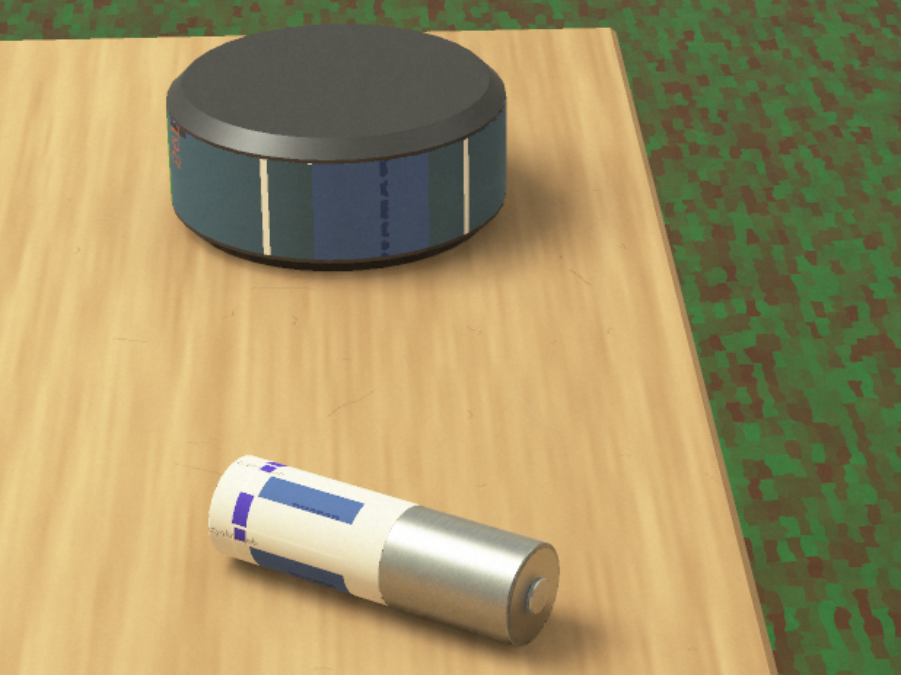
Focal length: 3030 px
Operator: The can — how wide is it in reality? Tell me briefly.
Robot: Just about 83 mm.
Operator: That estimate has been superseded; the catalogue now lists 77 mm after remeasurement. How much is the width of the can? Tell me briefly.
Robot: 77 mm wide.
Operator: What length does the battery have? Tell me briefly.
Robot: 68 mm.
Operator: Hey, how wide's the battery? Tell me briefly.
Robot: 19 mm
